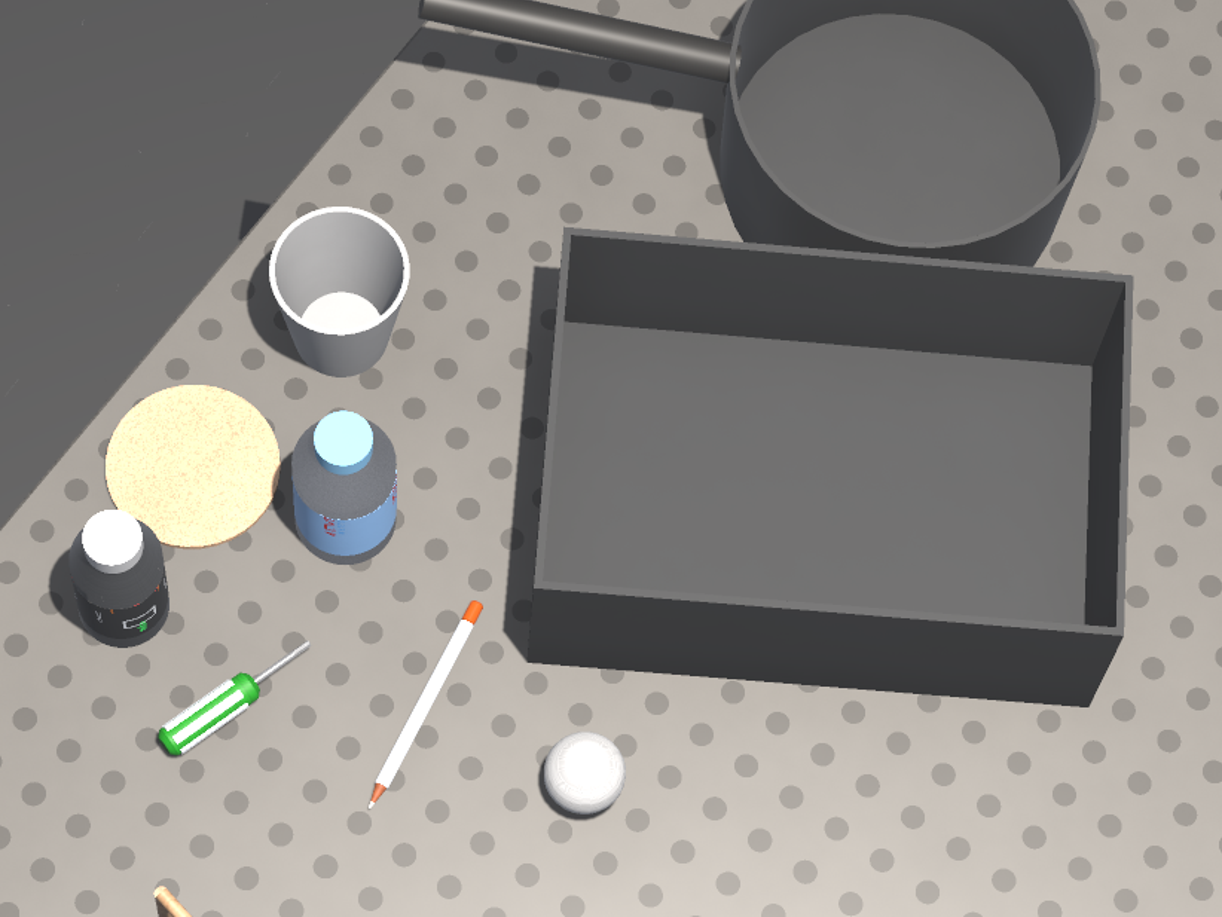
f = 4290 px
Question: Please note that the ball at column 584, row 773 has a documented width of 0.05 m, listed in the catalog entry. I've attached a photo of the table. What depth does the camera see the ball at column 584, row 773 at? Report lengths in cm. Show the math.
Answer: Actual size ≈ 5.0 cm (as stated)
Edge pixels: (556, 801), (613, 744)
Apparent size = √((613 − 556)² + (801 − 744)²) = 81 px
Depth = focal length × actual size / apparent size = 4290 × 5.0 / 81 = 264.8 cm
